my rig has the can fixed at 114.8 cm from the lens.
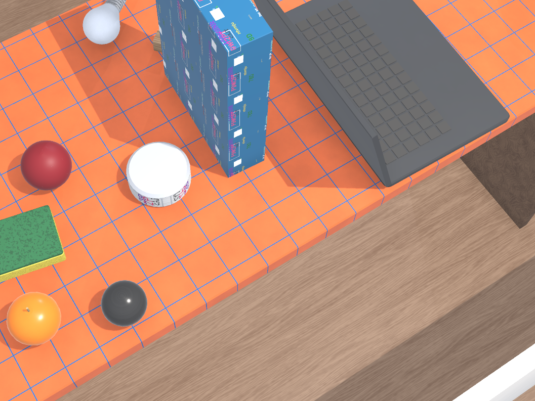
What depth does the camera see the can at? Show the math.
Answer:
Depth ≈ 114.8 cm, as given
So the depth is 114.8 cm.
